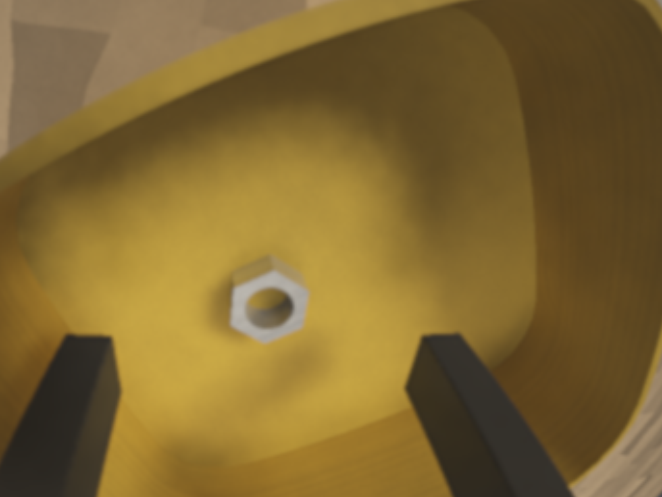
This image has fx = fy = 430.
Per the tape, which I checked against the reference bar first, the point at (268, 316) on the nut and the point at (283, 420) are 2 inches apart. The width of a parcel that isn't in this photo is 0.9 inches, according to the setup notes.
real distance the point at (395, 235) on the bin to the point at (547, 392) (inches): 3.3
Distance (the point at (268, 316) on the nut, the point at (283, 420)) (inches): 2
